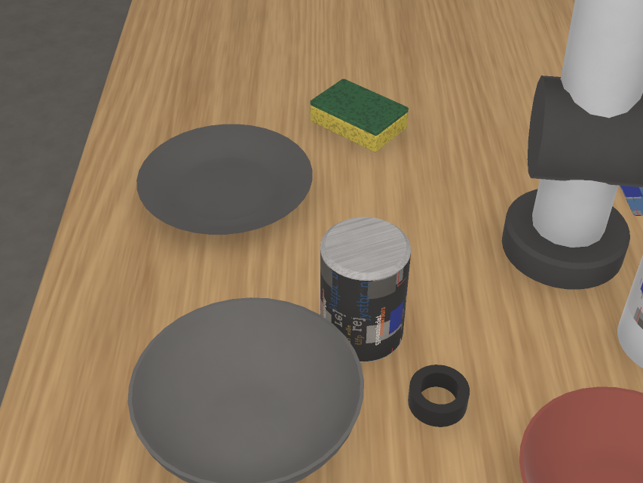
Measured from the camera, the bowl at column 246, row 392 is 73 cm away.
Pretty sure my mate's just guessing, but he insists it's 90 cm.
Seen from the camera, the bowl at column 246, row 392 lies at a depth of 73 cm.
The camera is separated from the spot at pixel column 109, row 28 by 270.8 cm.
